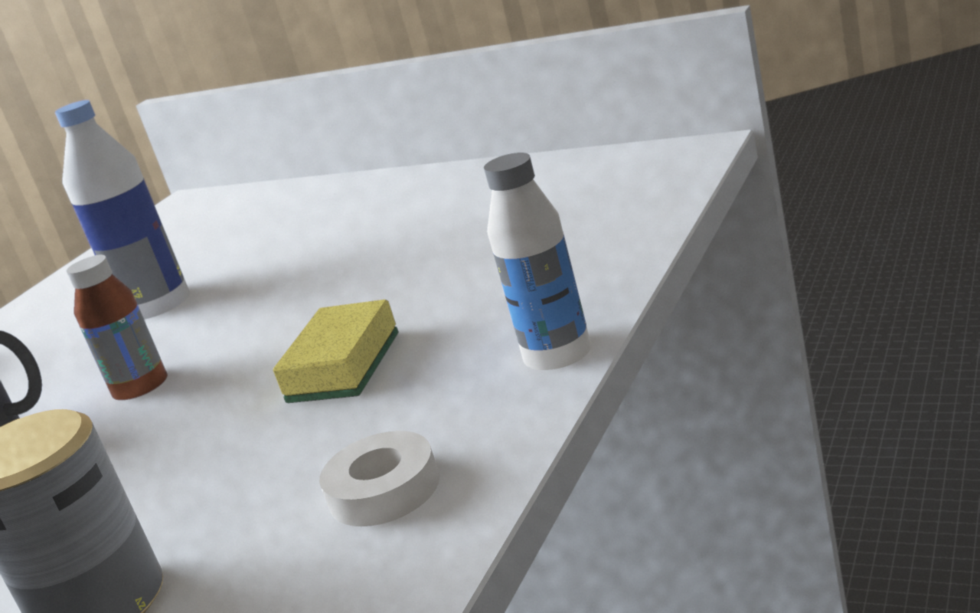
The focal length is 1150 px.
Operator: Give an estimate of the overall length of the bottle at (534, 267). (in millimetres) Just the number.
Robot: 143
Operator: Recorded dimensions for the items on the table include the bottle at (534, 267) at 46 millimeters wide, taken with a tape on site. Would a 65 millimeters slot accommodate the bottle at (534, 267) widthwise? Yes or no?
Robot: Yes.
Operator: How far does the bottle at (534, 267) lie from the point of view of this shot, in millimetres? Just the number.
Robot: 721
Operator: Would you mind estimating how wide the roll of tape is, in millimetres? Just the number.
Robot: 65
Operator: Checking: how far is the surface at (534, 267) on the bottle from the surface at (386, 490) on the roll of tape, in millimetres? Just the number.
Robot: 174
